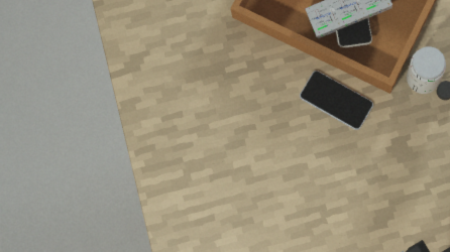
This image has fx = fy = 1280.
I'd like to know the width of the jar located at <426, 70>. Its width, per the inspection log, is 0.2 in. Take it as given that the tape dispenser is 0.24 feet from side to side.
It looks closer to 0.2 feet, so I'd double-check that 0.2 in.

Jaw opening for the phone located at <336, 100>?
0.2 feet

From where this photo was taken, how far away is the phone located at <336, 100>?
9 feet

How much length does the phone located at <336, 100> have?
0.5 feet

